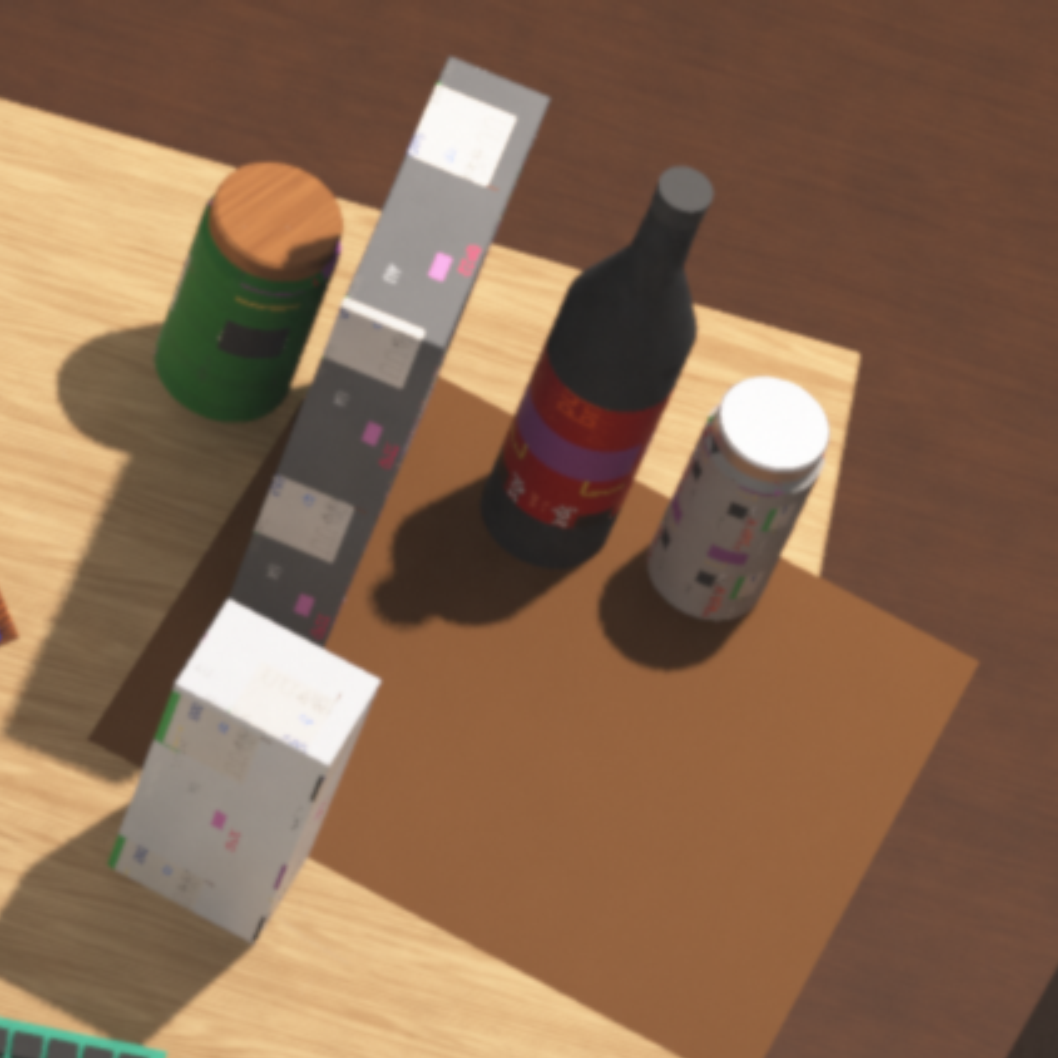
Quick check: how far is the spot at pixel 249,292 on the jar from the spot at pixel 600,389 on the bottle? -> 0.2 m
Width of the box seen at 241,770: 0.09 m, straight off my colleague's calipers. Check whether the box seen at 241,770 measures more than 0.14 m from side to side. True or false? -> False
